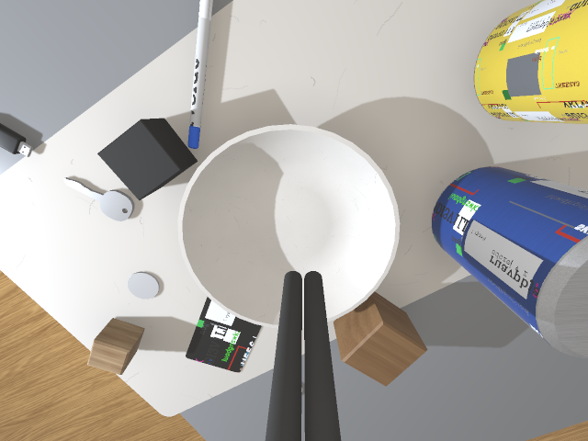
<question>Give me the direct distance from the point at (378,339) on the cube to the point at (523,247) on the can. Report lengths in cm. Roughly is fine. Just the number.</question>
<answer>11</answer>
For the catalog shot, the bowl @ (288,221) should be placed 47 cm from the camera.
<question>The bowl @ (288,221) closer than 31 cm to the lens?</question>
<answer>yes</answer>
